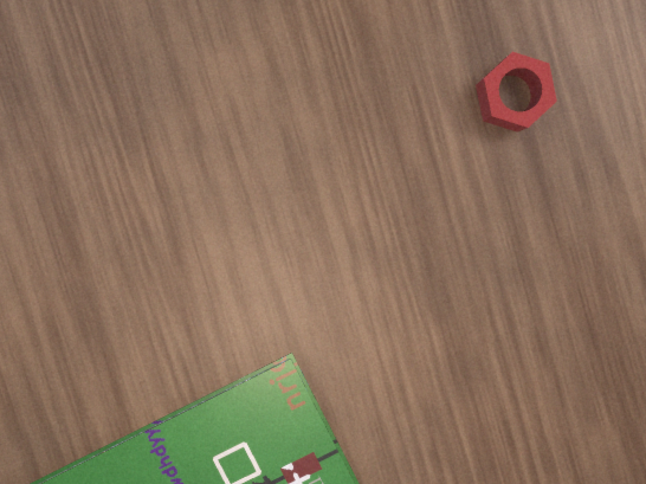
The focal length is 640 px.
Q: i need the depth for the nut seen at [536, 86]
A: Around 0.252 m
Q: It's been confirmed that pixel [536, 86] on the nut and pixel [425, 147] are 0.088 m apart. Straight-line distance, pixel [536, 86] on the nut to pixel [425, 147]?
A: 0.088 m
